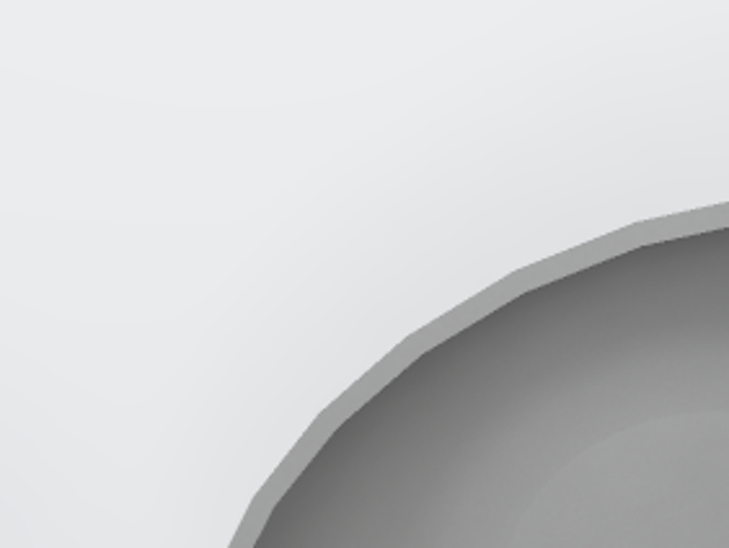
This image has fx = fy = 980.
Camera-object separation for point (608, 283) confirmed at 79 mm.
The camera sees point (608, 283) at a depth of 79 mm.
